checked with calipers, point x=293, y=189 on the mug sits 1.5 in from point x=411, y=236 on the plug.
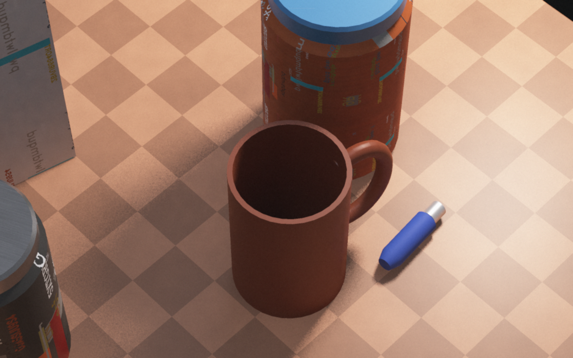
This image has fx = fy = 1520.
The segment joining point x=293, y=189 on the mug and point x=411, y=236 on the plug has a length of 1.5 in.
